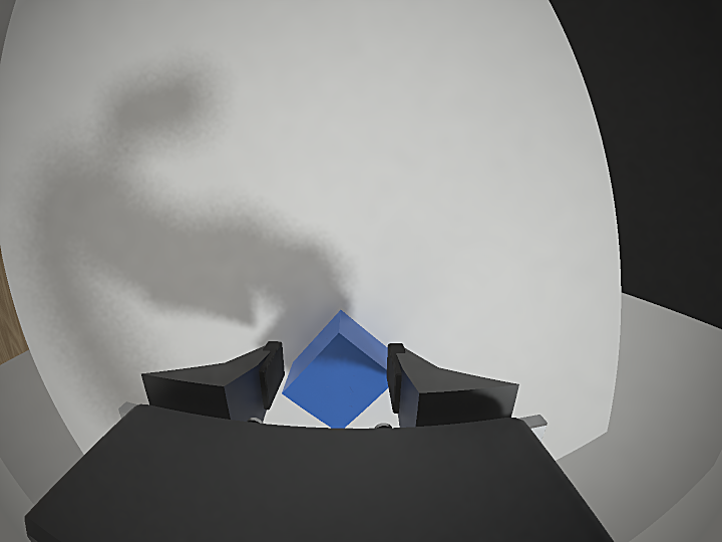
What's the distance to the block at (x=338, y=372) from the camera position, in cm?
14.4
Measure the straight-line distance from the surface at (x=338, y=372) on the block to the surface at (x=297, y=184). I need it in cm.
10
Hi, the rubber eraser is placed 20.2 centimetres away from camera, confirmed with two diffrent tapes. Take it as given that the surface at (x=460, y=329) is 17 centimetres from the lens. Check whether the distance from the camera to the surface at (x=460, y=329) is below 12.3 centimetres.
No.
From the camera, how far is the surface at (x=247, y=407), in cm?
8.8
